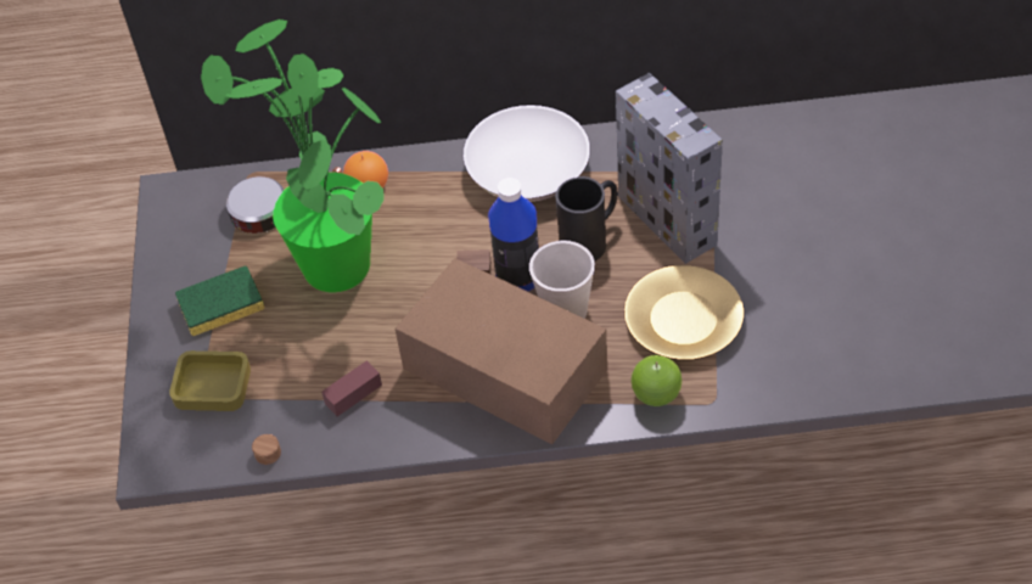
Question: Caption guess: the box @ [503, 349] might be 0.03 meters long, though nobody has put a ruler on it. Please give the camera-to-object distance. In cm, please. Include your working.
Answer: True size ≈ 25.3 cm
Edges: (415, 304), (590, 392)
Apparent size = √((590 - 415)² + (392 - 304)²) = 196 px
Focal length ≈ 1610 px
Depth = focal length · true size / apparent size = 1610 · 25.3 / 196 = 207.8 cm
